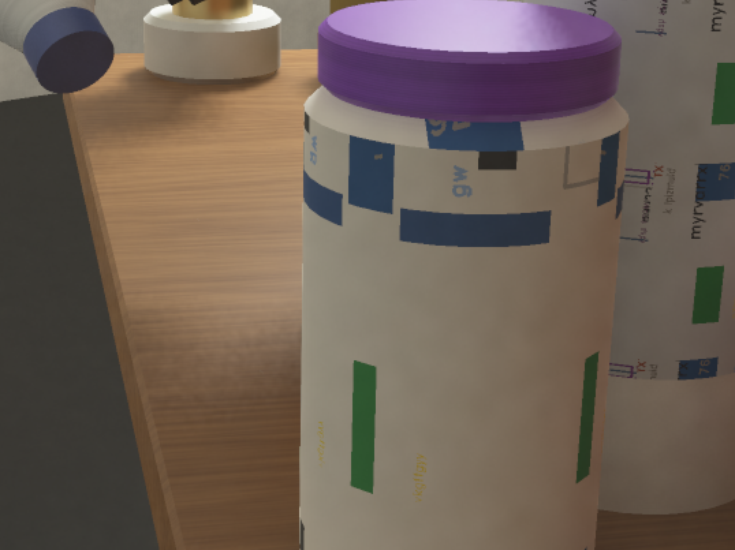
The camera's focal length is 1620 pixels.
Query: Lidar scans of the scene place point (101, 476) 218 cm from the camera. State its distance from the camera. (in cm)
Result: 218
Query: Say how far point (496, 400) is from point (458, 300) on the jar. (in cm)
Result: 2.6
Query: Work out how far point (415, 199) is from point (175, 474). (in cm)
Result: 14.9
